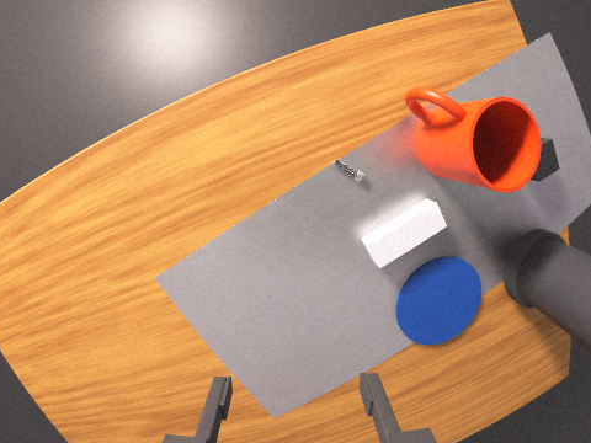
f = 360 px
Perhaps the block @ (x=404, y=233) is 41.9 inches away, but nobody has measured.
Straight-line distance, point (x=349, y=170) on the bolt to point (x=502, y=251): 7.7 inches.
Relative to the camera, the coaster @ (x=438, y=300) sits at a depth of 13.5 inches.
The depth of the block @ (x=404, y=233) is 12 inches.
